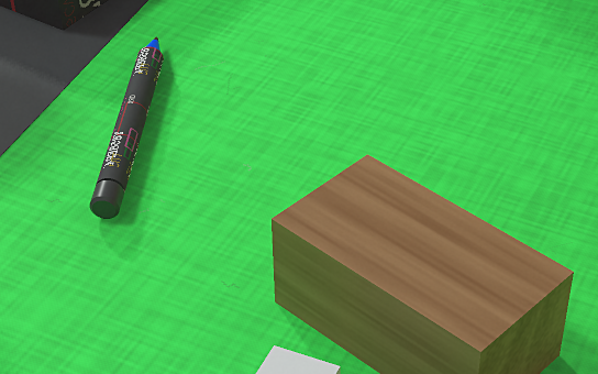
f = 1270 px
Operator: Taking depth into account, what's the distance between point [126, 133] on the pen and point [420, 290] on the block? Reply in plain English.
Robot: Around 138 mm, point to point.
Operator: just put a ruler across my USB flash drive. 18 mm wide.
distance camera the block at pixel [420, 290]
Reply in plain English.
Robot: Around 334 mm.
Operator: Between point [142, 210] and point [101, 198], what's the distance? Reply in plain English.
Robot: About 15 mm.
